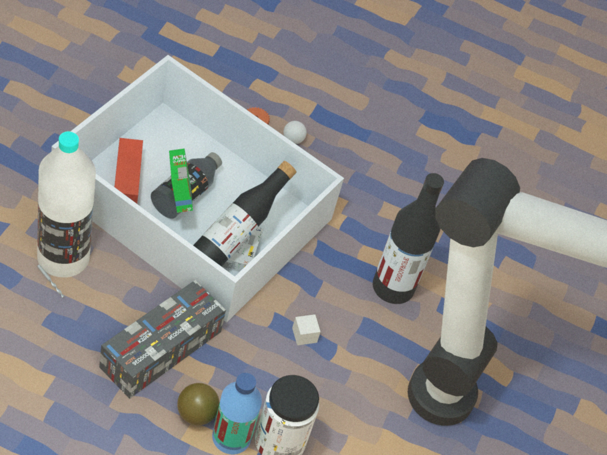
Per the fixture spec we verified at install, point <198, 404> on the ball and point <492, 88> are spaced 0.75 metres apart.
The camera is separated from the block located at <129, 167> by 1.87 metres.
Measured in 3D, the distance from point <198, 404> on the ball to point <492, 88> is 0.75 metres.
